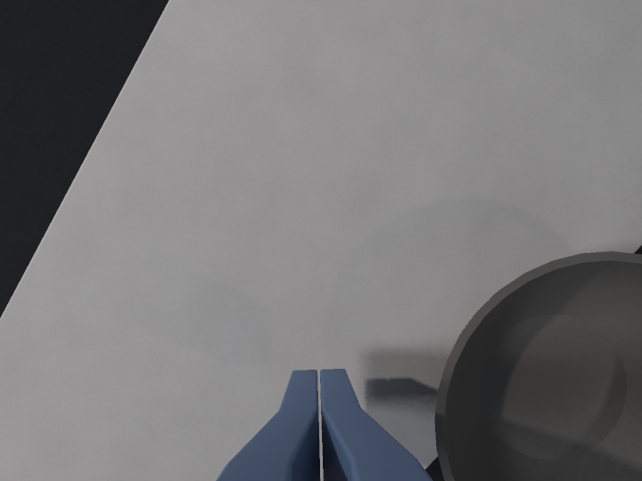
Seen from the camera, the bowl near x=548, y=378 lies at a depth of 15.3 centimetres.
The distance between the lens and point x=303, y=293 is 15.7 centimetres.
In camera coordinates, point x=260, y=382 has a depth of 15.8 centimetres.
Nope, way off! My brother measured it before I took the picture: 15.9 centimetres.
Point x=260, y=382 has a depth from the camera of 15.9 centimetres.
